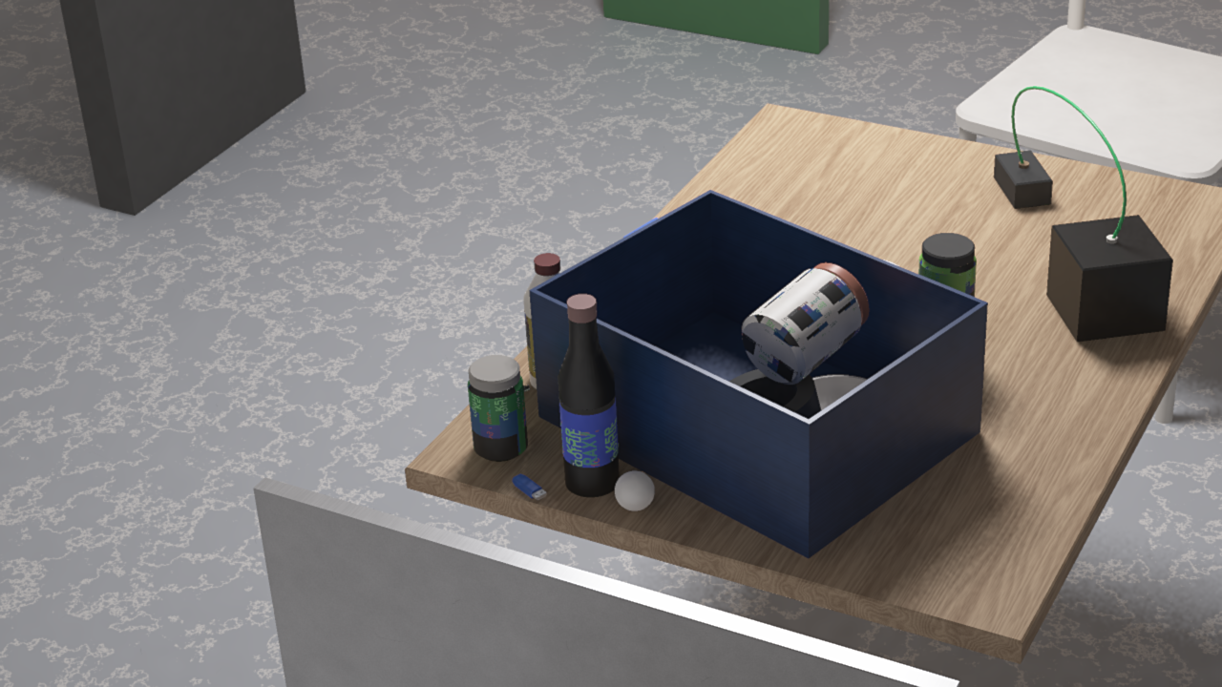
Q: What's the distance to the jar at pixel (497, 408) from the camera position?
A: 7.7 feet
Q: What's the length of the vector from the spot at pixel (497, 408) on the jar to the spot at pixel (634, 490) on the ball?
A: 0.6 feet
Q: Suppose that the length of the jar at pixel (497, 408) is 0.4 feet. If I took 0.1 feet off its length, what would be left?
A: 0.3 feet
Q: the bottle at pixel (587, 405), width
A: 0.2 feet
